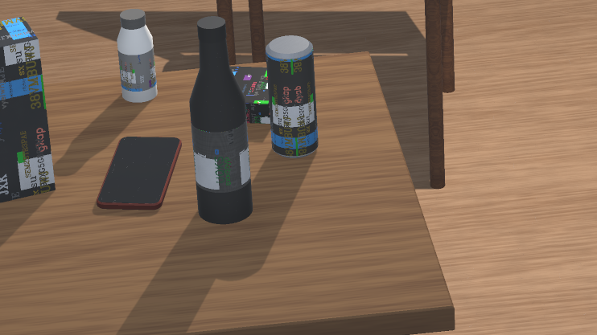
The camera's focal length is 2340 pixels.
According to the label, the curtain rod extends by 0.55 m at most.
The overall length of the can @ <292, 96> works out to 0.14 m.
